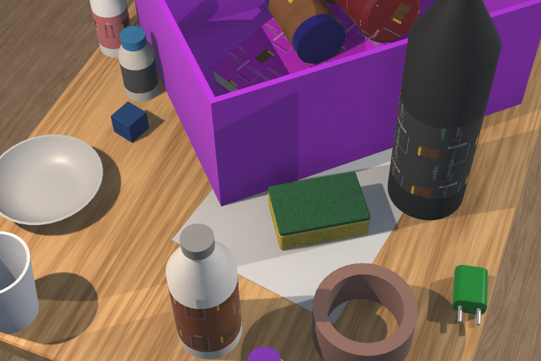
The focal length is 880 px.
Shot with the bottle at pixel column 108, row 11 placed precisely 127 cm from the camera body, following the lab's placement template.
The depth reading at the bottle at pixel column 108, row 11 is 127 cm.
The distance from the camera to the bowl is 118 cm.
